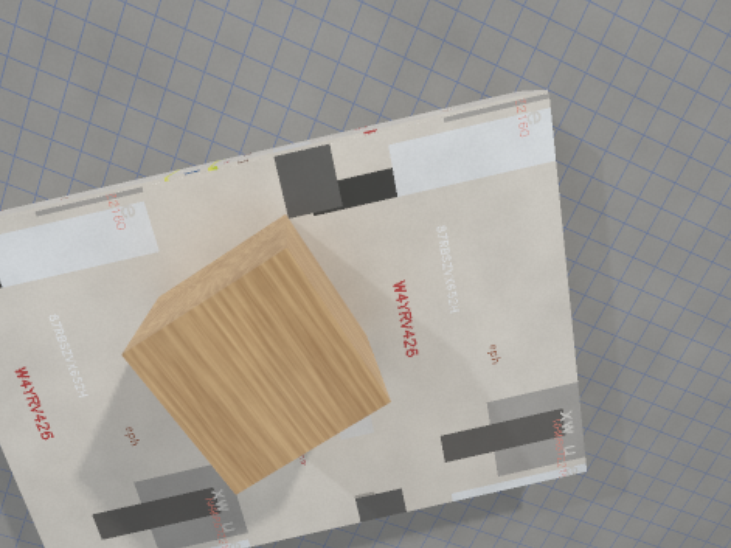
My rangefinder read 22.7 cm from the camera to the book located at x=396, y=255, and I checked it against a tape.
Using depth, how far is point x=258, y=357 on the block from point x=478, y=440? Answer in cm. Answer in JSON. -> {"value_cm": 11.7}
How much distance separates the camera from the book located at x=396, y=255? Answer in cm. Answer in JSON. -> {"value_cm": 22.7}
